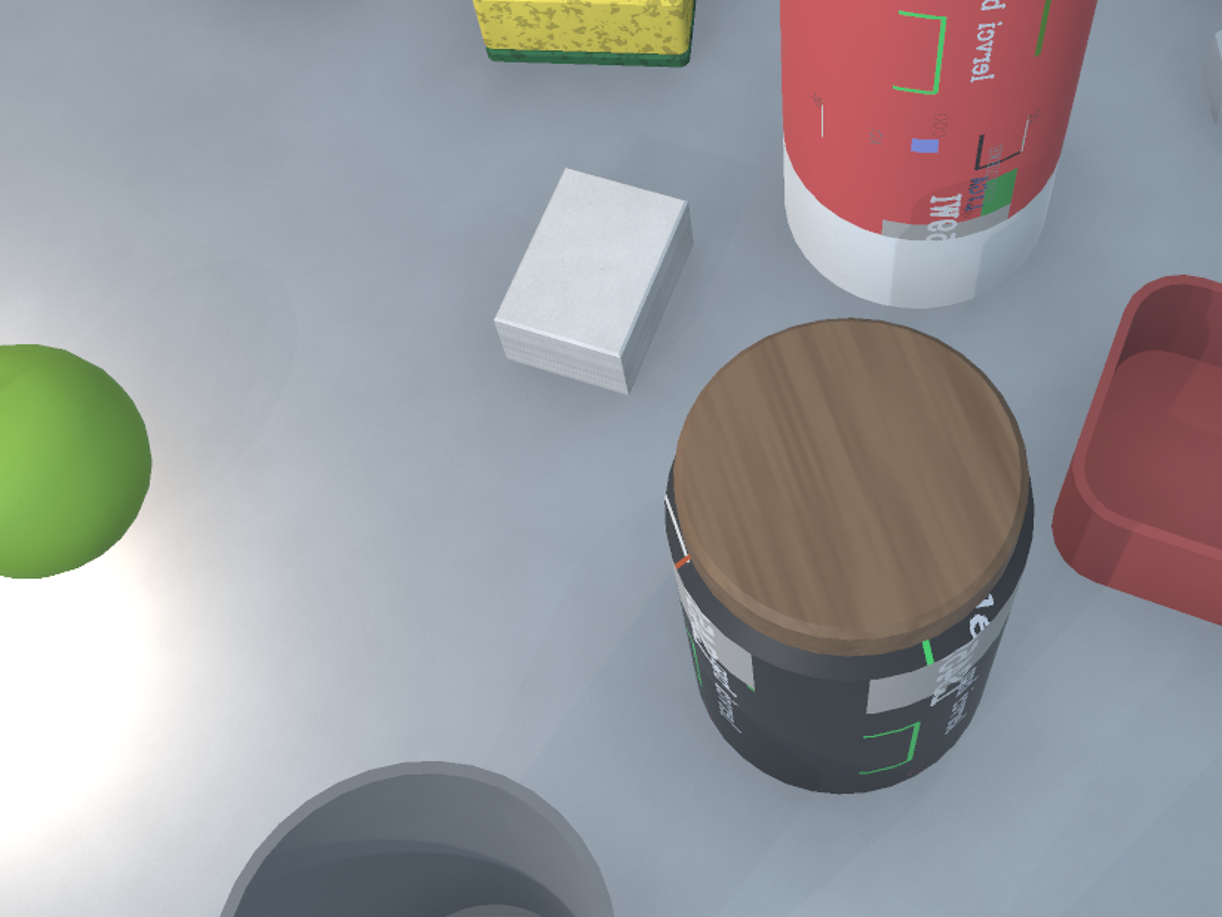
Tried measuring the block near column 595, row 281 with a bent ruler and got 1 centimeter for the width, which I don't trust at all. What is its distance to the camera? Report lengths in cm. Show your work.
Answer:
Actual size: about 4.7 cm
Endpoints: (527, 249), (665, 308)
Size in pixels = sqrt((665 - 527)^2 + (308 - 249)^2) = 150 px
Focal length: about 1620 px
Distance from the camera = focal length * actual size / size in pixels = 1620 * 4.7 / 150 = 50.8 cm
